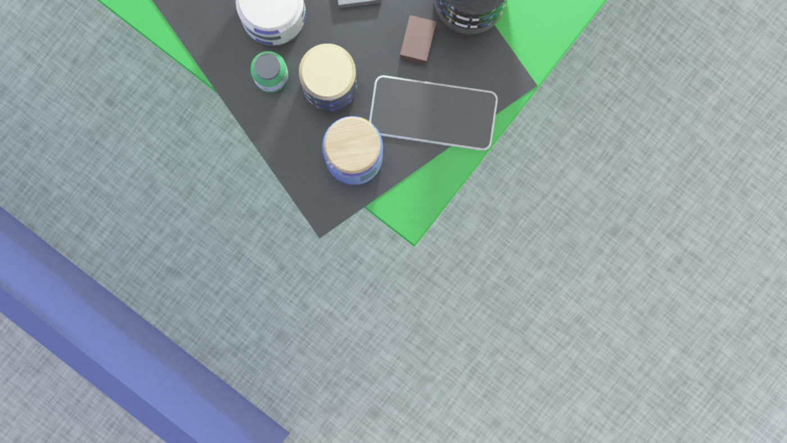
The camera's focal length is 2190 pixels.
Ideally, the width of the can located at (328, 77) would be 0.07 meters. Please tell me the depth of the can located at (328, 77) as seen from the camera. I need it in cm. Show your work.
True span ≈ 6.5 cm
Opposite edges: (300, 81), (355, 73)
Apparent span = √((355 − 300)² + (81 − 73)²) = 56 px
Distance = focal length × true span / apparent span = 2190 × 6.5 / 56 = 254.2 cm
